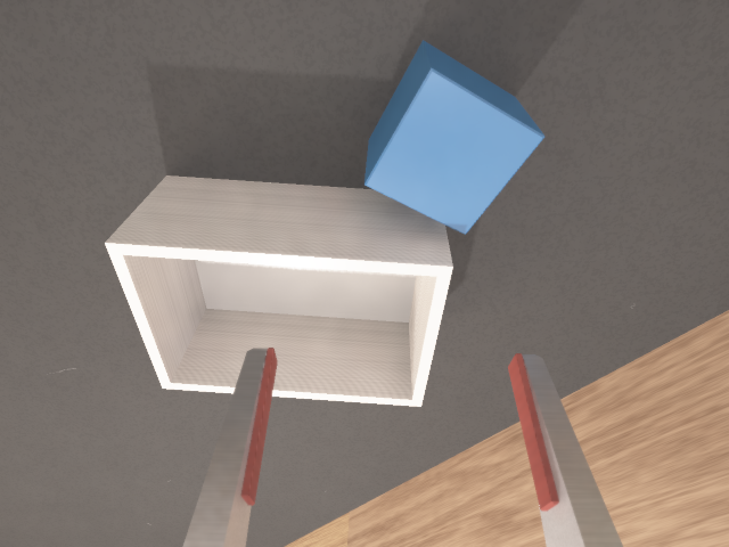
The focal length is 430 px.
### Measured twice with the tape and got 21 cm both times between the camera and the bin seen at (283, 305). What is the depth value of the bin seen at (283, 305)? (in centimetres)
21 cm

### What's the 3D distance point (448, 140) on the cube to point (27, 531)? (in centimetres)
roughly 54.5 cm

